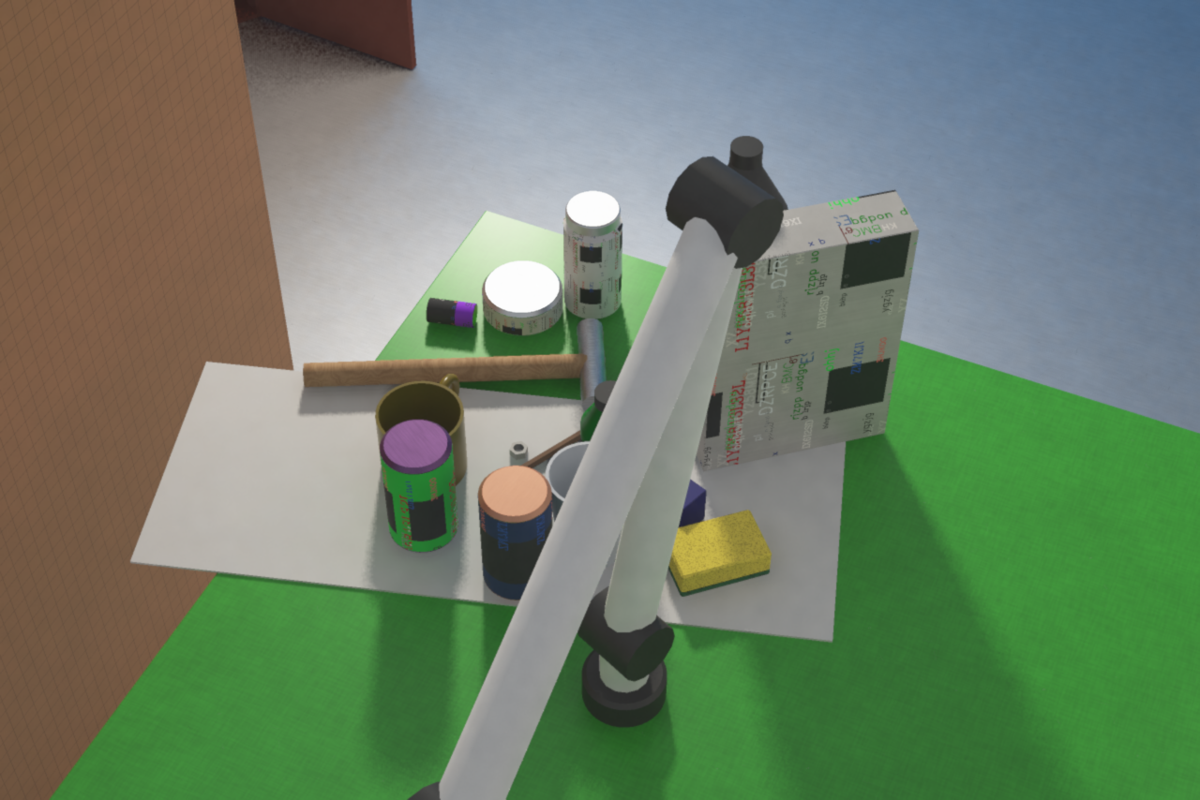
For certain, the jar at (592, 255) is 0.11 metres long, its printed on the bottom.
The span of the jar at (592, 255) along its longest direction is 0.11 metres.
